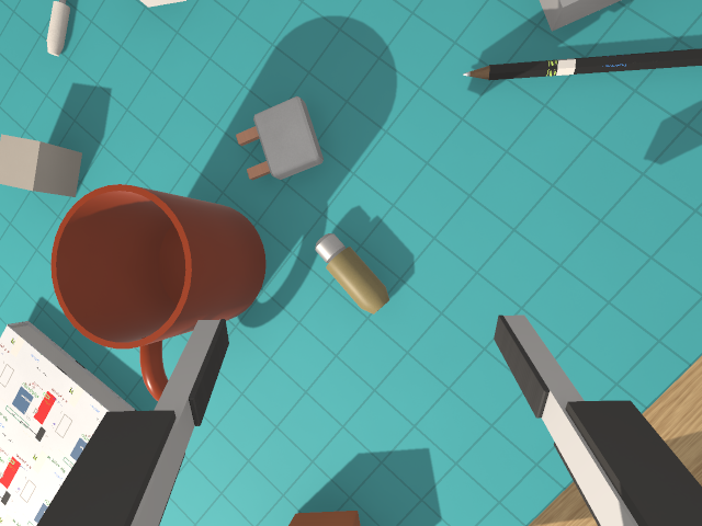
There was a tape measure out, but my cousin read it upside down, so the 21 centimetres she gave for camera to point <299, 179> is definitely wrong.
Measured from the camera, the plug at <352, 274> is 23 centimetres away.
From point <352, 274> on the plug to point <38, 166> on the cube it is 21 centimetres.
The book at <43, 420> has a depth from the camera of 28 centimetres.
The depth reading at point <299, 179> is 25 centimetres.
